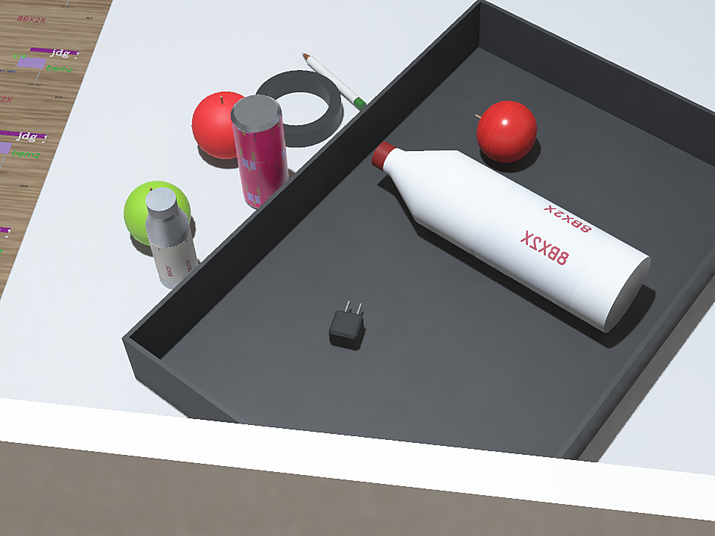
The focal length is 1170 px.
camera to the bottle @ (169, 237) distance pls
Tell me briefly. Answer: 117.2 cm, roughly.
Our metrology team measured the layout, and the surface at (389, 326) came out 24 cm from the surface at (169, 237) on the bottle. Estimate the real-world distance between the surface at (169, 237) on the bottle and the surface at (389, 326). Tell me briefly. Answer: 24 cm
